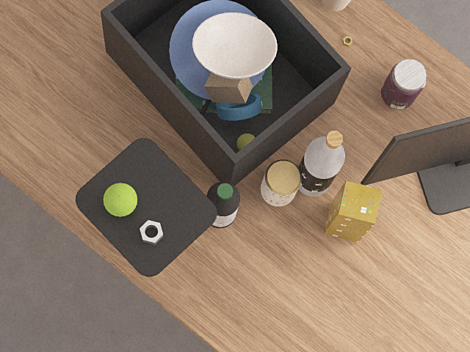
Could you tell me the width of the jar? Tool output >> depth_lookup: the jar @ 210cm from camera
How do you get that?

Distance from the camera = 210.0 cm (as stated)
Edges: (389, 74), (419, 94)
Size in pixels = √((419 - 389)² + (94 - 74)²) = 36 px
Focal length ≈ 1090 px
Physical size = distance from the camera × size in pixels / focal length = 210.0 × 36 / 1090 = 6.9 cm
